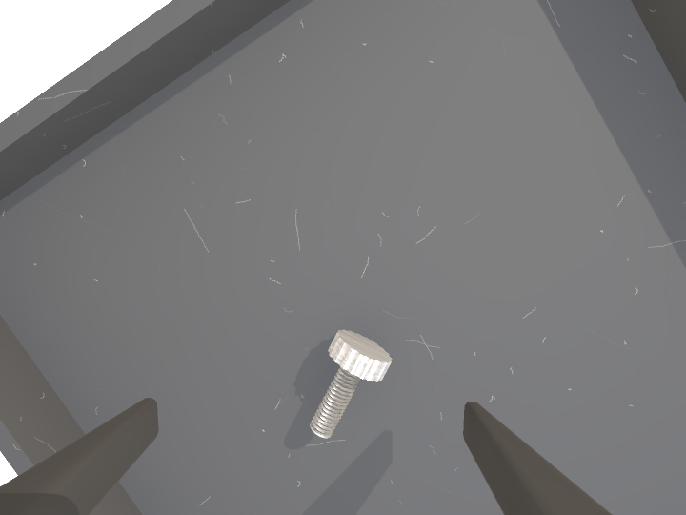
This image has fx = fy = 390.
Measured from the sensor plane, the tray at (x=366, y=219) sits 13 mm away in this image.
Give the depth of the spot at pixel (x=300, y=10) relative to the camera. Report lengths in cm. 12.2 cm
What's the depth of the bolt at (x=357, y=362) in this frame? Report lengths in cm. 11.4 cm
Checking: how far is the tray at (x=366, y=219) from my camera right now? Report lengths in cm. I think there's been a mix-up: it looks like 12.8 cm, not 13 mm.
